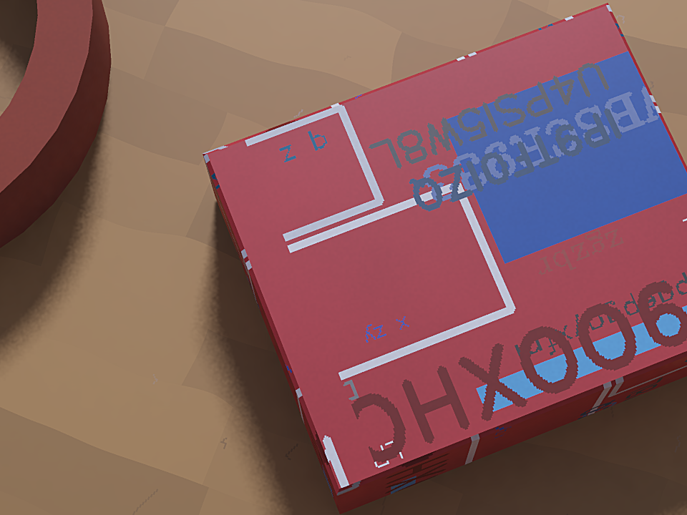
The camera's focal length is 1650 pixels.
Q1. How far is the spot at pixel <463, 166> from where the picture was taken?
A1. 314 mm

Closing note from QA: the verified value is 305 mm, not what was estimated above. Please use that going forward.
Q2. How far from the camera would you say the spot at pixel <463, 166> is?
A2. 305 mm

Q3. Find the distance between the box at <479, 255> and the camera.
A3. 300 mm

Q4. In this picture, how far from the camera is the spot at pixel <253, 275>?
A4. 300 mm

